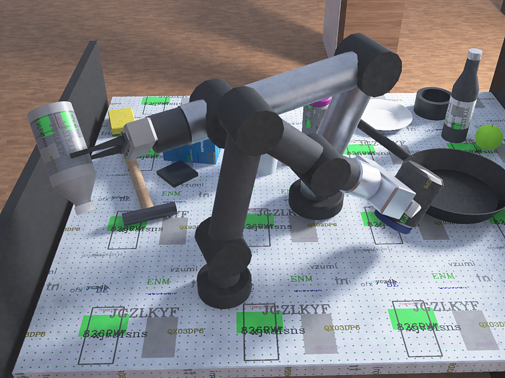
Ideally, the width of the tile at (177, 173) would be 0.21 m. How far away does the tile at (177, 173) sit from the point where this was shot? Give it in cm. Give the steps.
Physical size ≈ 7.2 cm
Endpoints: (163, 179), (191, 167)
Apparent size = √((191 - 163)² + (179 - 167)²) = 30 px
Focal length ≈ 560 px
Depth = focal length × physical size / apparent size = 560 × 7.2 / 30 = 134.4 cm
